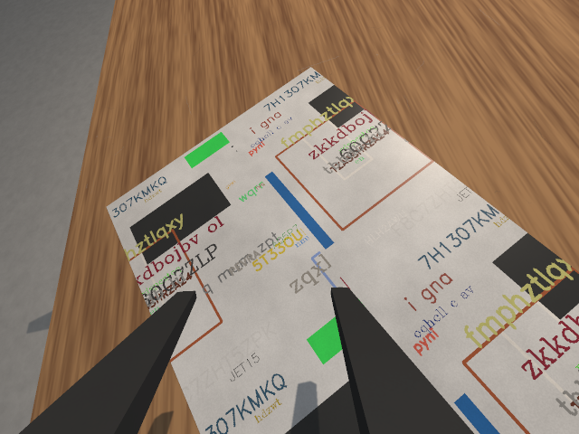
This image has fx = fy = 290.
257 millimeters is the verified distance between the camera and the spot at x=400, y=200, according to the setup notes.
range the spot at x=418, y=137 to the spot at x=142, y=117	335 millimeters
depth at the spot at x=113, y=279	283 millimeters
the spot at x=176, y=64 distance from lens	409 millimeters
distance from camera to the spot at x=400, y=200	257 millimeters
